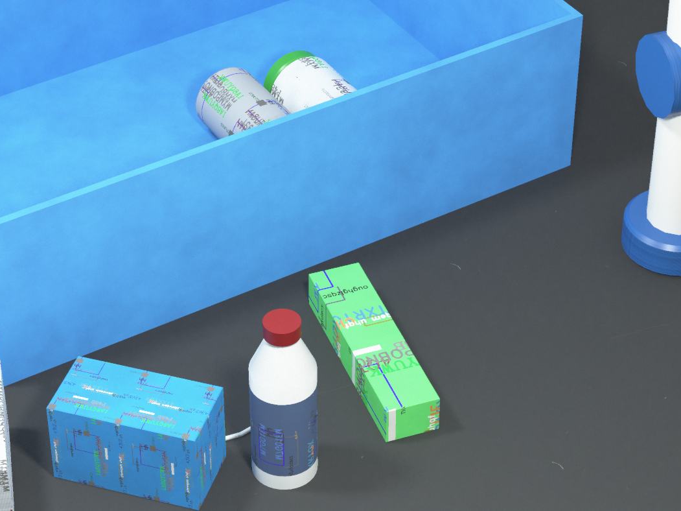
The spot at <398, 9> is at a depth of 7.4 feet.
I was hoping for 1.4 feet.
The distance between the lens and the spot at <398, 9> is 7.4 feet.
